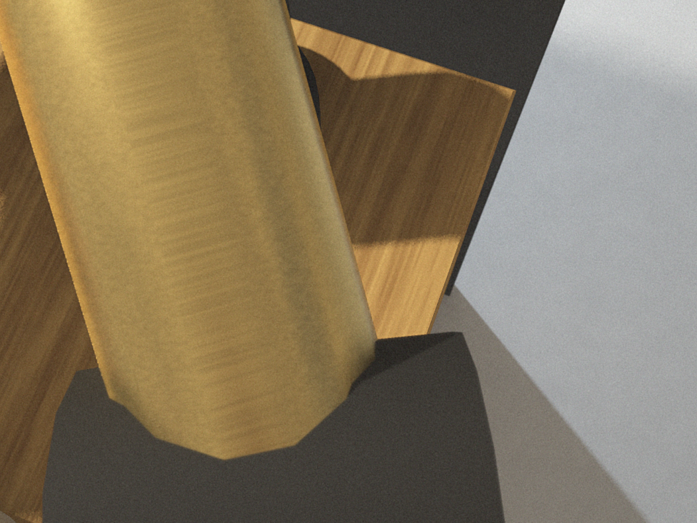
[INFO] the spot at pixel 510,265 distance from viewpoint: 129 cm
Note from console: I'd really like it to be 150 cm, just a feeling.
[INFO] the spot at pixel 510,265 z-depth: 129 cm
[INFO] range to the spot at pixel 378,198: 55 cm
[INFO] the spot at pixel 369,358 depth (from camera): 24 cm
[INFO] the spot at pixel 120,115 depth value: 21 cm
